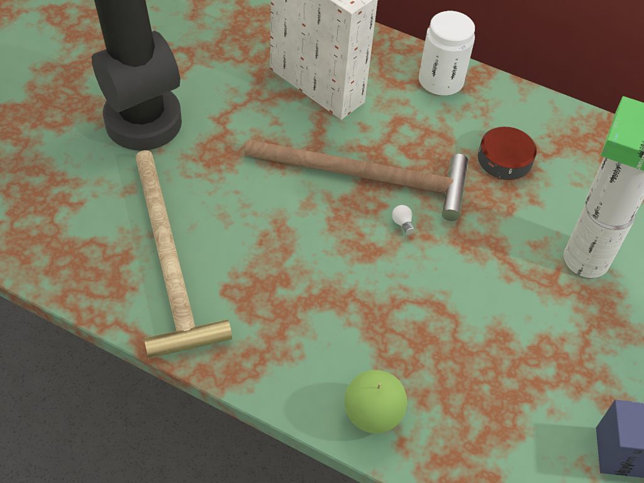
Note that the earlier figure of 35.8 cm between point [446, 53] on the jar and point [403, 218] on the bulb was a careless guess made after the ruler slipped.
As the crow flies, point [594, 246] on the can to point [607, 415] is 23.8 cm.
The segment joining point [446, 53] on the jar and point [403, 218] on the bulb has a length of 28.9 cm.
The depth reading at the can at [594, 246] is 124.1 cm.
